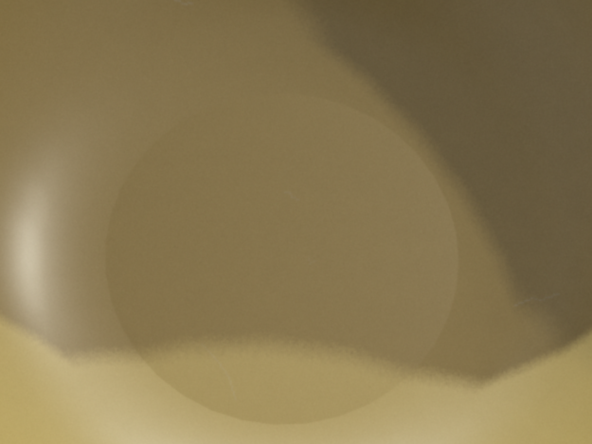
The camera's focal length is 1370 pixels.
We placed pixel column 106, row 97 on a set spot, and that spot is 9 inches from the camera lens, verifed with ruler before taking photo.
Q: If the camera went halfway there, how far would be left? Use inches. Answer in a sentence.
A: That comes to 4.5 inches.
